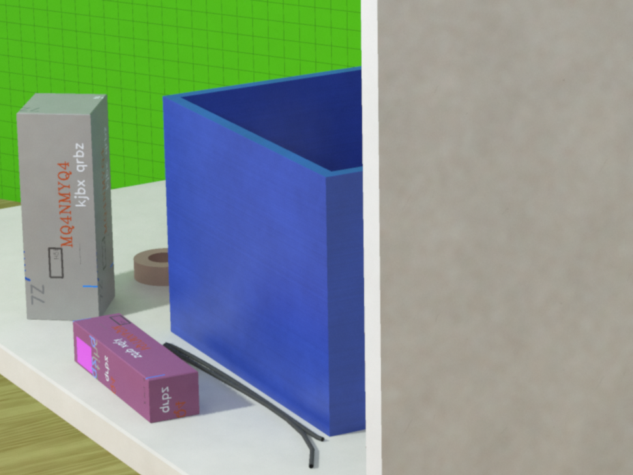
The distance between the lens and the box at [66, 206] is 2.53 m.
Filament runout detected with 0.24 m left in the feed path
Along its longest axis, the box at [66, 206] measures 0.21 m.
